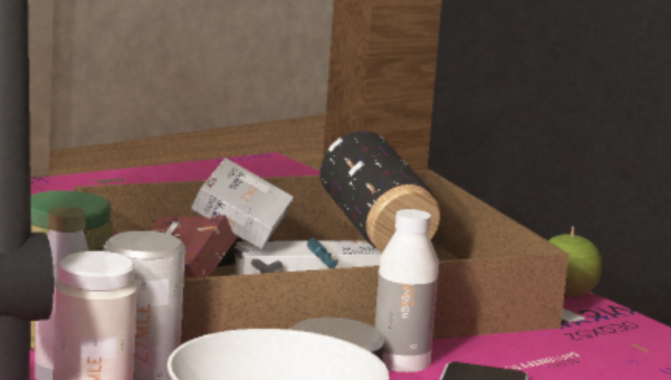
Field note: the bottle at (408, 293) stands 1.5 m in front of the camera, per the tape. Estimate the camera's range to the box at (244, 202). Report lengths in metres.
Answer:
1.66
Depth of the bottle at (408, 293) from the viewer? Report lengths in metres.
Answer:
1.5
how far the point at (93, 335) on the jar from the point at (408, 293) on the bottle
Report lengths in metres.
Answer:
0.29
